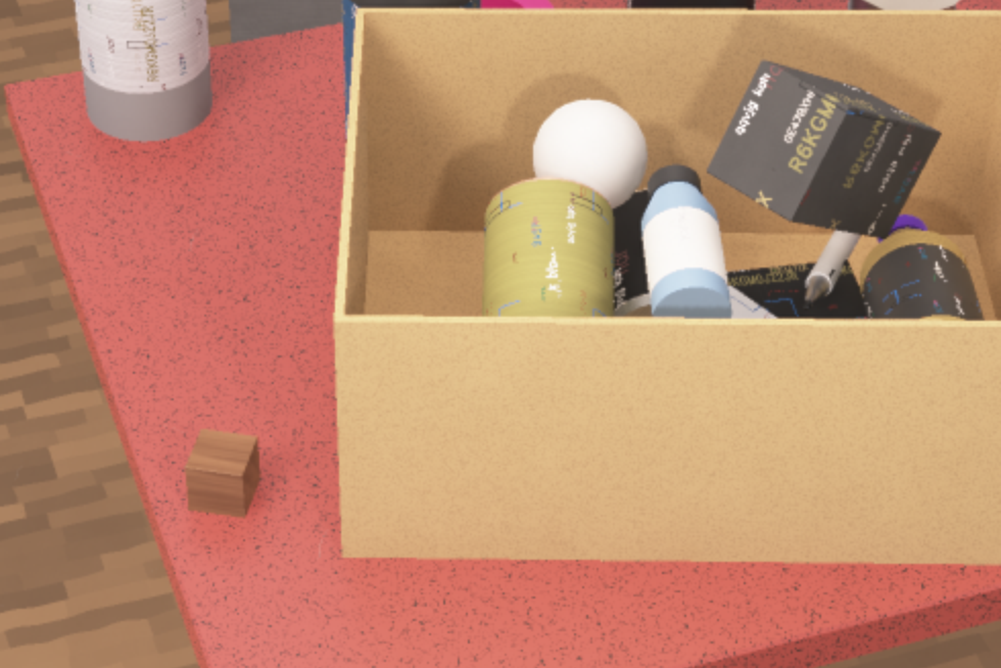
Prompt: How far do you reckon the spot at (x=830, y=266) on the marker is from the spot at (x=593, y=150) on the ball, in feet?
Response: 0.5 ft or so.

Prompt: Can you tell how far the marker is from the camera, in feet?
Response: The camera is 4.7 ft from the marker.

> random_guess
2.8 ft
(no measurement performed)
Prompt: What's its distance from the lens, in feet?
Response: Close to 4.7 ft.

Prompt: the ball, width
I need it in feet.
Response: 0.2 ft, roughly.

